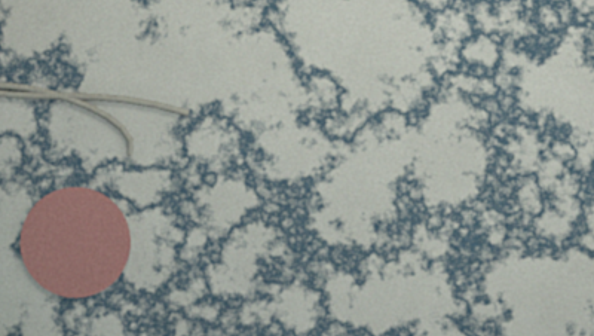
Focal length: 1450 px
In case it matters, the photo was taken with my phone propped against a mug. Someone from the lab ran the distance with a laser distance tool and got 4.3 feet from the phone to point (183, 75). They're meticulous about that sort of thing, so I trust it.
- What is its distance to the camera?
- 4.3 feet
